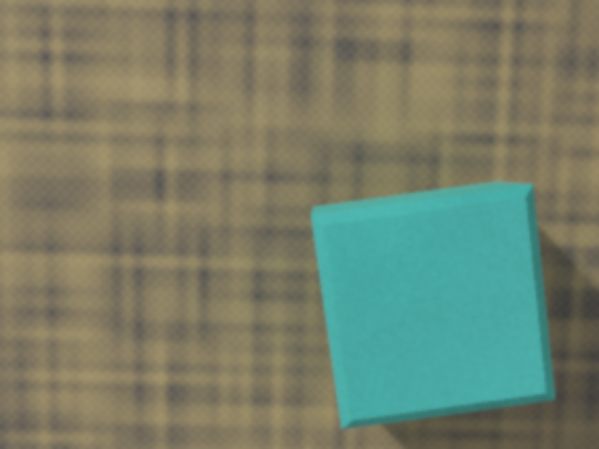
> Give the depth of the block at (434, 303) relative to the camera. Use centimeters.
11.7 cm.
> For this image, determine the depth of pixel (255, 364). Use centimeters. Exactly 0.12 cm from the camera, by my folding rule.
0.12 cm can't be right. It looks like about 14.7 cm.
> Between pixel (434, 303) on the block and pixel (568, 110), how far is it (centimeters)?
4.6 cm.
